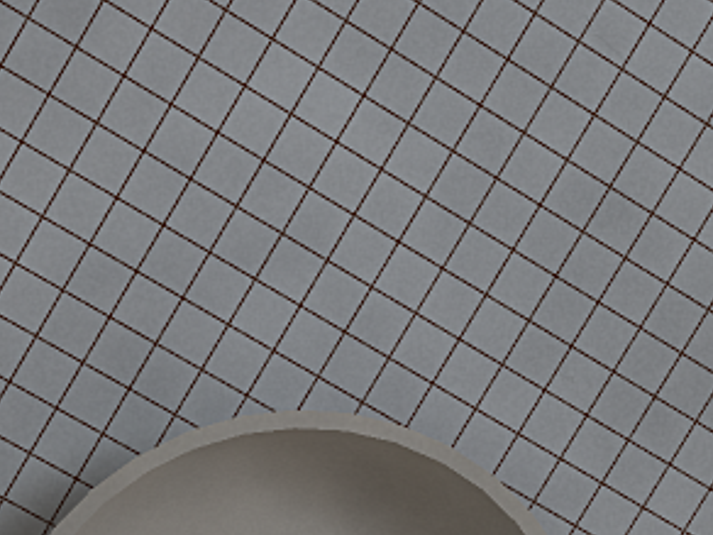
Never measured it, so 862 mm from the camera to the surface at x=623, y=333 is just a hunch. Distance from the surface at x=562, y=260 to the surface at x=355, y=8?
60 mm

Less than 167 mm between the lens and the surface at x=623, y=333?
no

